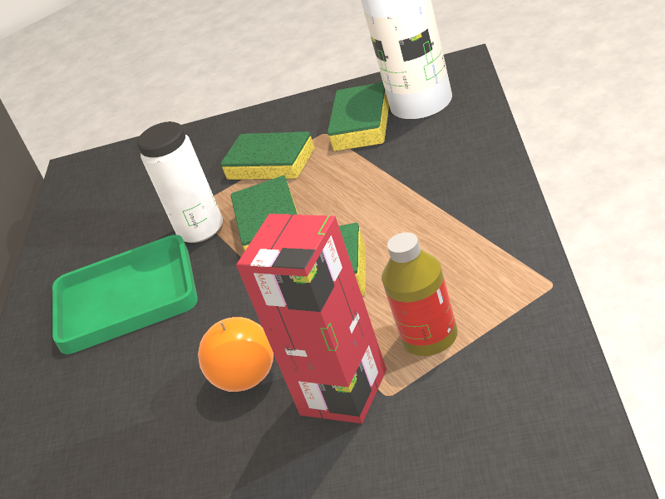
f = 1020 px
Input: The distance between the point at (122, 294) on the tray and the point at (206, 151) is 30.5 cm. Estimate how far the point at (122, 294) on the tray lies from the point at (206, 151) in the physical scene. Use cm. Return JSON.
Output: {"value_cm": 30.5}
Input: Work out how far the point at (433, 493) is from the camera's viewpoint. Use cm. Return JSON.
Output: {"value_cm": 89.7}
